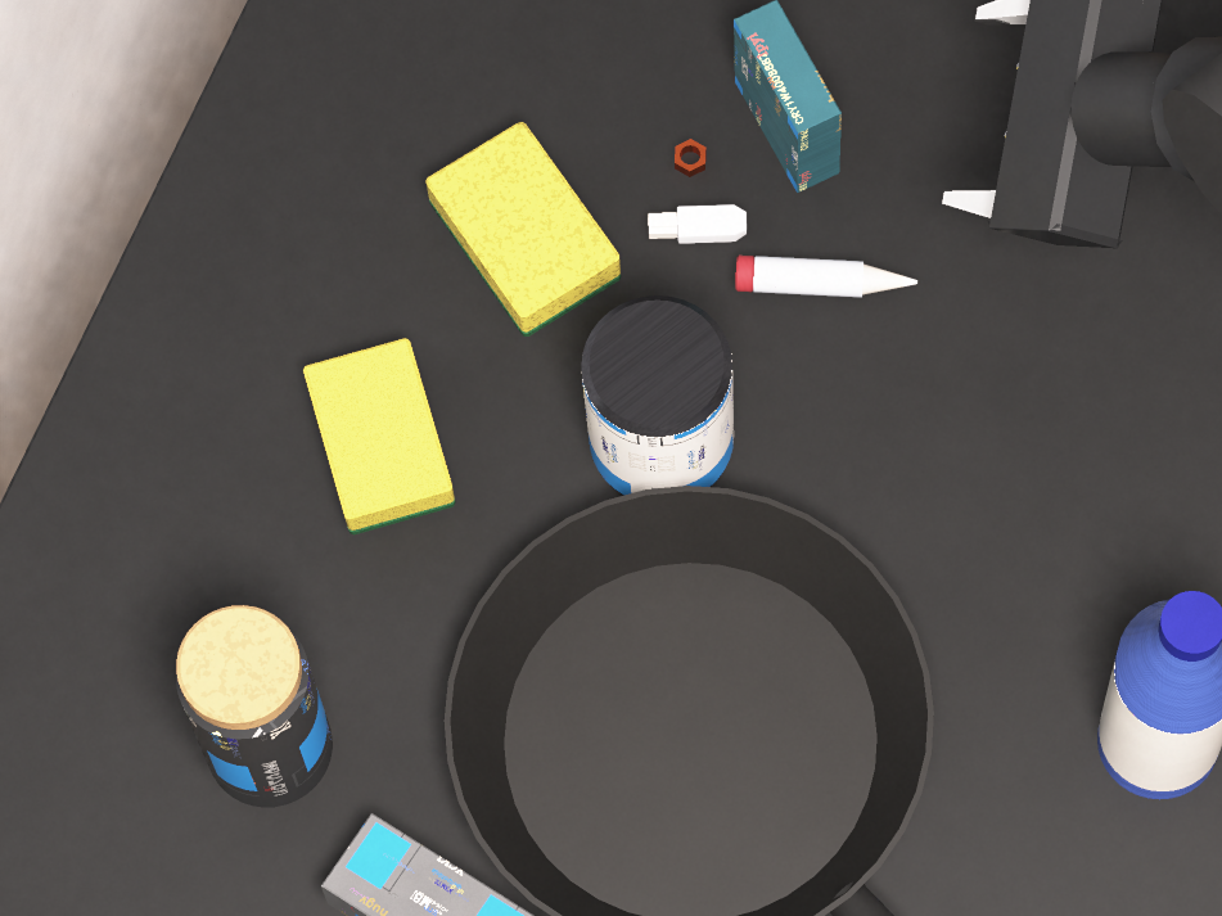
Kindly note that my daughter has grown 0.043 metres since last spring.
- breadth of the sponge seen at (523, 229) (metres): 0.06
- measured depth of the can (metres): 2.16
